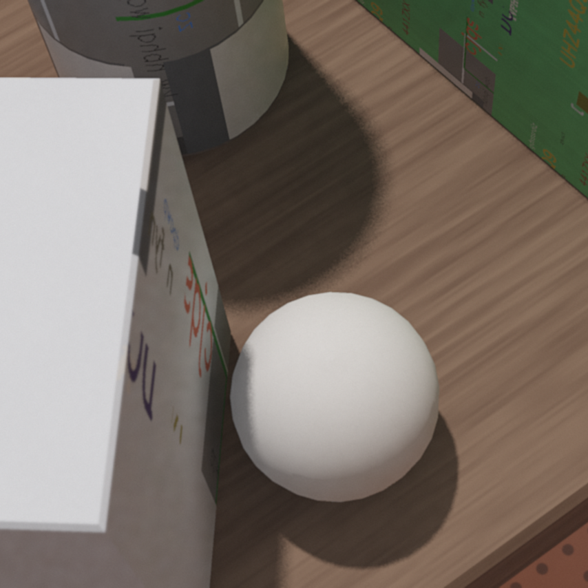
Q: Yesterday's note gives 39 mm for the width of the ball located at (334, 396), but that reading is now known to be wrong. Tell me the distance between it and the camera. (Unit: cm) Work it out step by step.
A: True size ≈ 3.9 cm
Endpoints: (230, 390), (438, 403)
Apparent size = sqrt((438 - 230)^2 + (403 - 390)^2) = 208 px
Focal length ≈ 1340 px
Depth = focal length * true size / apparent size = 1340 * 3.9 / 208 = 25.1 cm
